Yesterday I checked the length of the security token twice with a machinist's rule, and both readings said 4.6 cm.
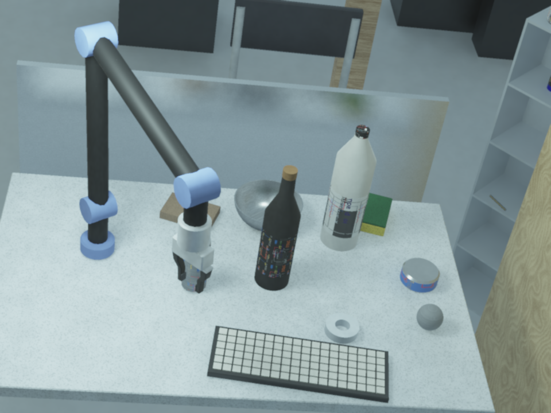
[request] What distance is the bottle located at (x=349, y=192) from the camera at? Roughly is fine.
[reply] approximately 224 cm
